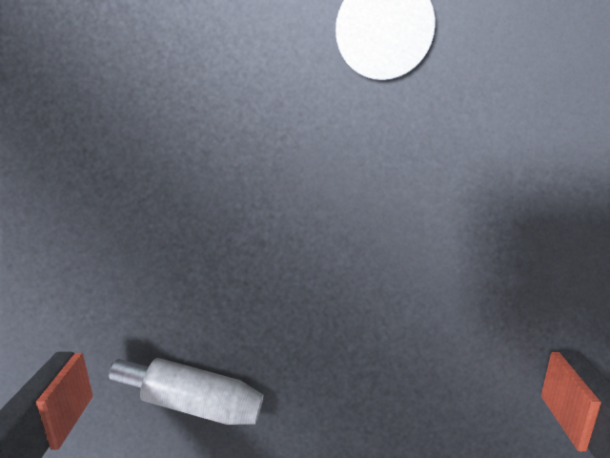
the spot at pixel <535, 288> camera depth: 0.101 metres
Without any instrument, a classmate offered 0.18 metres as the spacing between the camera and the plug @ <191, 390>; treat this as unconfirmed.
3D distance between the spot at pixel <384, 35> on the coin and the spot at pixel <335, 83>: 0.014 metres
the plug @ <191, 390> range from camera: 0.111 metres
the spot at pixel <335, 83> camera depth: 0.095 metres
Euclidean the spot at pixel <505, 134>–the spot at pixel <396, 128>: 0.023 metres
